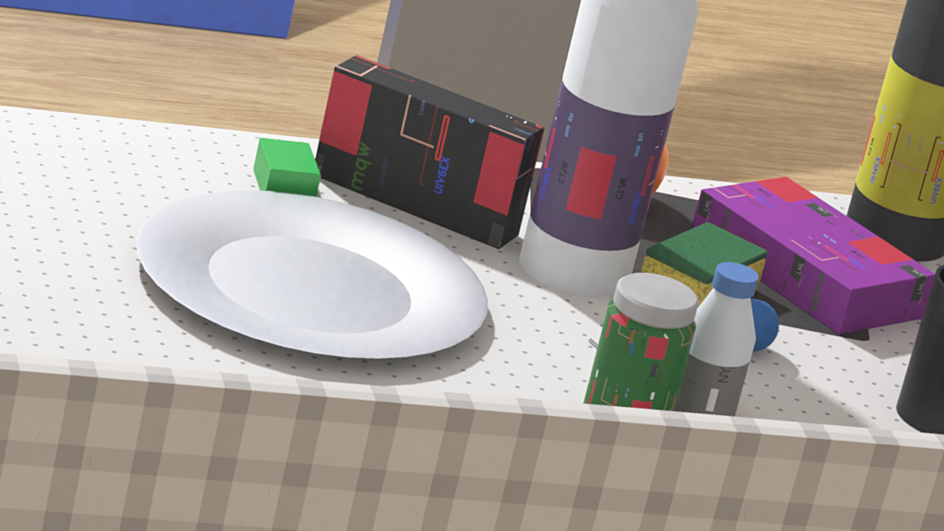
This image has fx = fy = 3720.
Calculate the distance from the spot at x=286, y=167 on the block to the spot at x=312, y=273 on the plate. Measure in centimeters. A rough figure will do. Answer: 13
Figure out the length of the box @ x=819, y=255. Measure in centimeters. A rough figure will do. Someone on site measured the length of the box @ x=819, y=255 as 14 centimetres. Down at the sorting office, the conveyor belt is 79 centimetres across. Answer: 14
